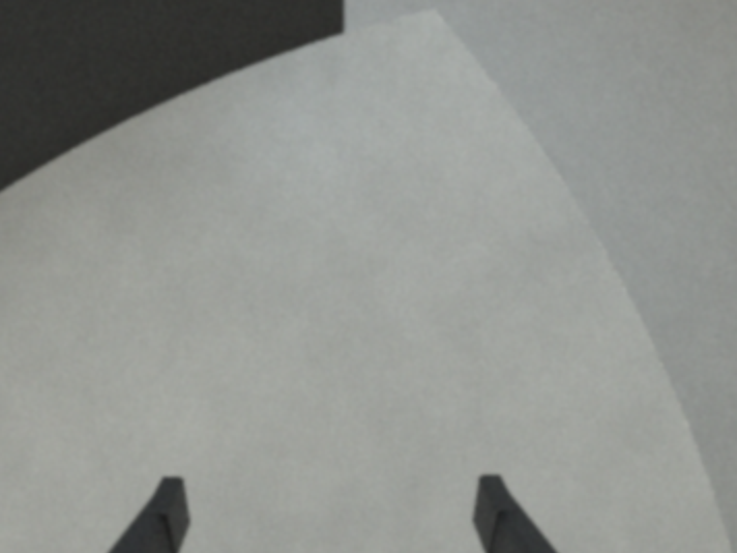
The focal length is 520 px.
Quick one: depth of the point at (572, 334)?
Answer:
24.1 centimetres.
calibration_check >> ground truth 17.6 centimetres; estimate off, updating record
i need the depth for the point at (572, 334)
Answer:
17.6 centimetres.
